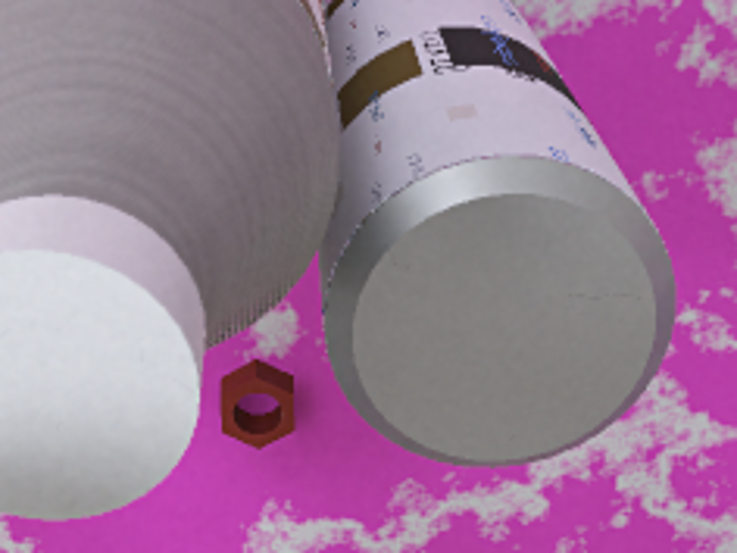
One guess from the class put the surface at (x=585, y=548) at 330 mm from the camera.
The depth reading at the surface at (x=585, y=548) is 386 mm.
